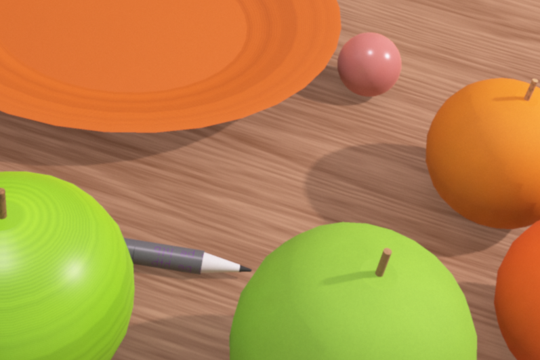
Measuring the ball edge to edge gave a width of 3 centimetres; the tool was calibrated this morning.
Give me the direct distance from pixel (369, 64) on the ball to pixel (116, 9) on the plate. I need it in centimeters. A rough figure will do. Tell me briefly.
I get 13 centimetres.

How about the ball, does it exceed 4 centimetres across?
no

